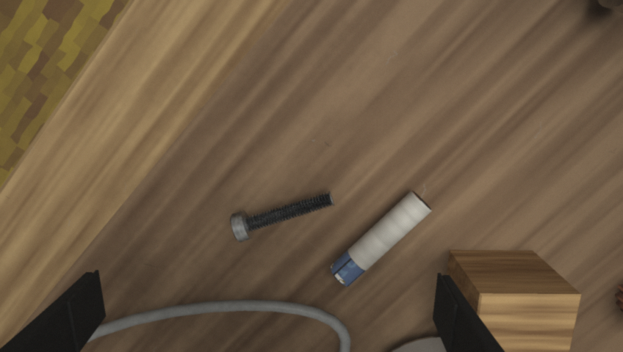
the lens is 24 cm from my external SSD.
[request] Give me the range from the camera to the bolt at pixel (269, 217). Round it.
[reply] approximately 16 cm
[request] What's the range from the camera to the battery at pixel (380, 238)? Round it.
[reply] approximately 16 cm
